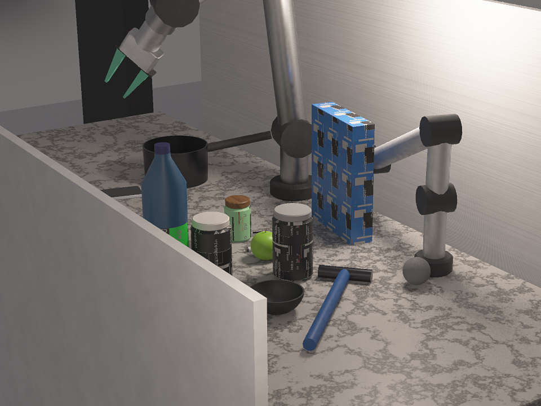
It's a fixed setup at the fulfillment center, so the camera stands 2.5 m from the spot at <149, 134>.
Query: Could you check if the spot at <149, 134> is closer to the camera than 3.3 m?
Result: yes
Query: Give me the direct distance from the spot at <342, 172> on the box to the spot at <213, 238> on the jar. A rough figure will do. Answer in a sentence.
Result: The spot at <342, 172> on the box and the spot at <213, 238> on the jar are 0.3 m apart.
